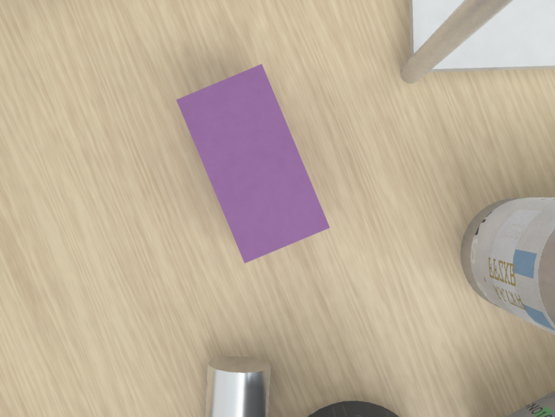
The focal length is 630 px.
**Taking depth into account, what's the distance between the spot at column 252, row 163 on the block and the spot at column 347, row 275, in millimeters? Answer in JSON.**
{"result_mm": 80}

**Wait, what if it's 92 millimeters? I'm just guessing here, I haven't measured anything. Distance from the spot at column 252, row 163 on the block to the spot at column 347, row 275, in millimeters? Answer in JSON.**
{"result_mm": 80}

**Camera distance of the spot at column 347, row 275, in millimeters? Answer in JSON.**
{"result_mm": 282}

